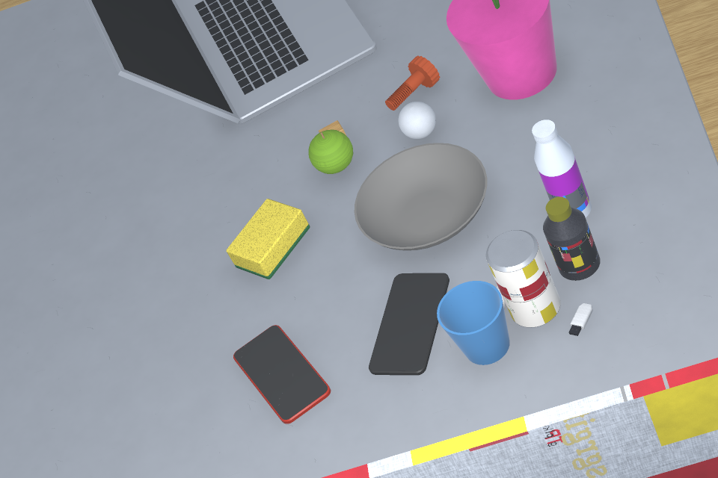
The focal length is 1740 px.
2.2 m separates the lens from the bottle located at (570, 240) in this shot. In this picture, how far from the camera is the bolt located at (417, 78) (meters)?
approximately 2.56 m
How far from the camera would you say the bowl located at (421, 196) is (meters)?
approximately 2.44 m
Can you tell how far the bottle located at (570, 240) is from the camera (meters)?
2.2 m
